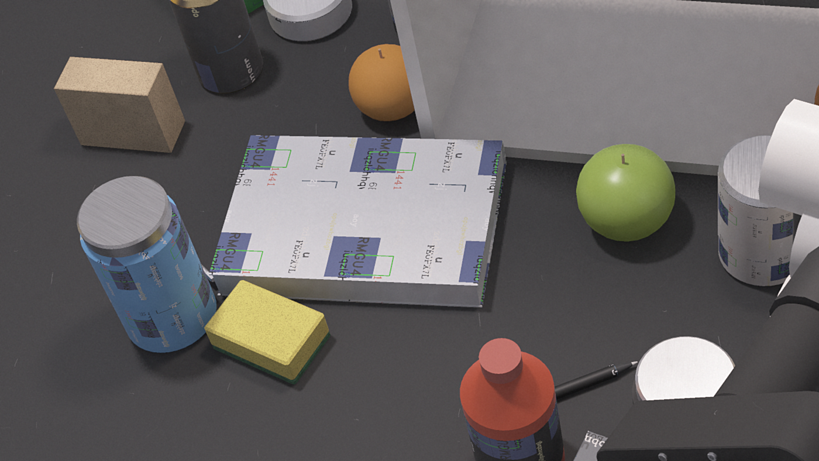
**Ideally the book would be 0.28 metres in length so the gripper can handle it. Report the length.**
0.24 metres

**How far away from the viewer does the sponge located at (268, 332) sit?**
1.28 metres

